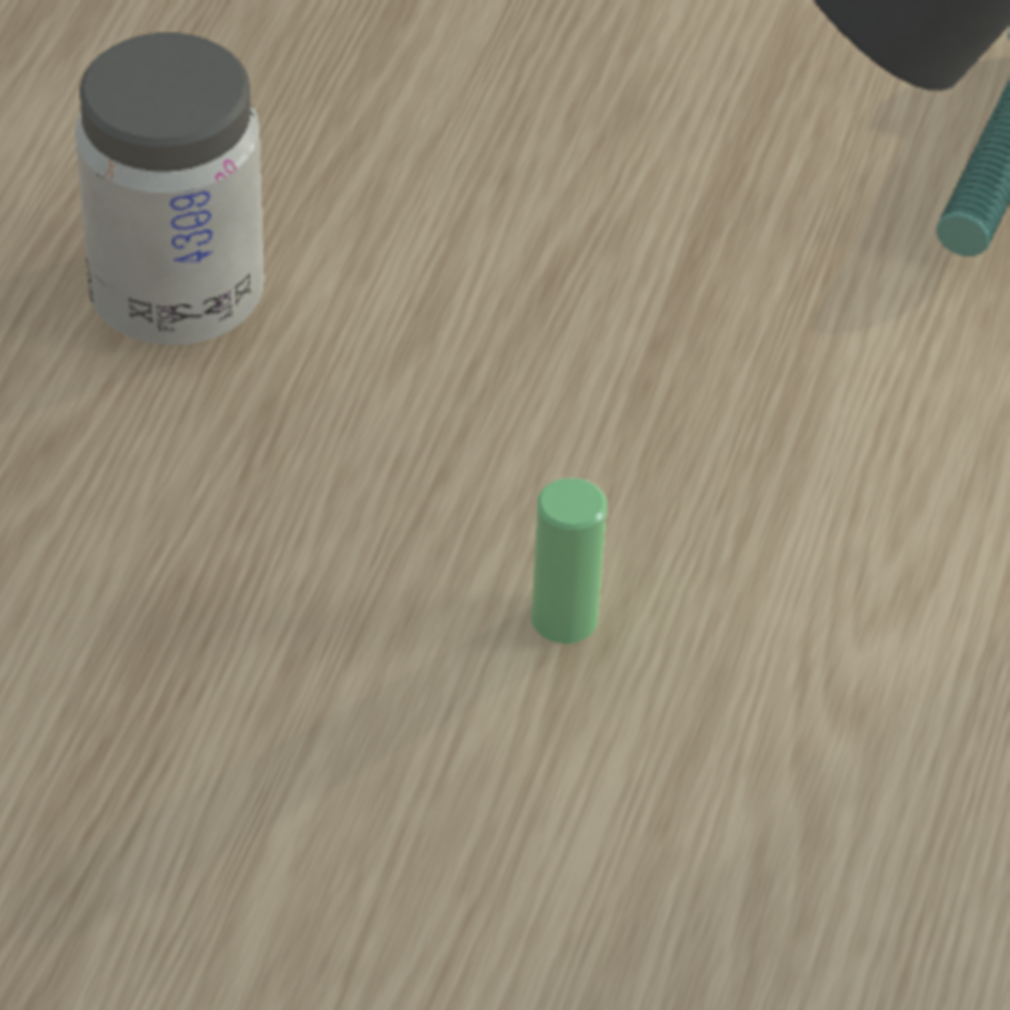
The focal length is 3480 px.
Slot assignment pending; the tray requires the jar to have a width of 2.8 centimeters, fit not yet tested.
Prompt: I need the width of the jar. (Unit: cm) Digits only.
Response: 5.9

